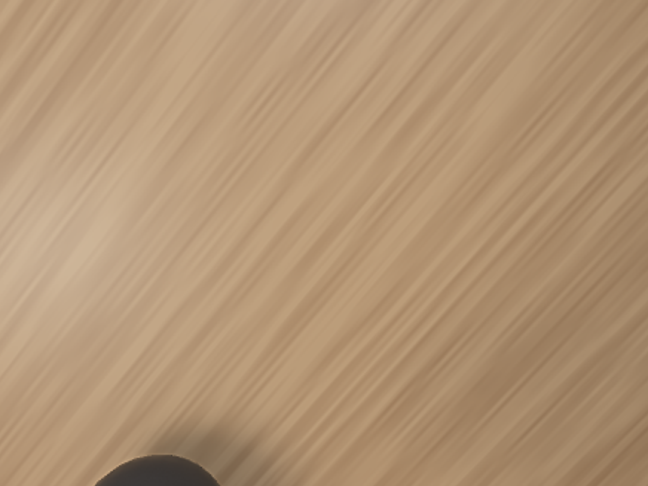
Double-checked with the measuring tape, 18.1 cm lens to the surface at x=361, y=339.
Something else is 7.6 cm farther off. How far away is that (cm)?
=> 25.7 cm
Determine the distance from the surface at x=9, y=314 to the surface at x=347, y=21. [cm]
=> 14.3 cm
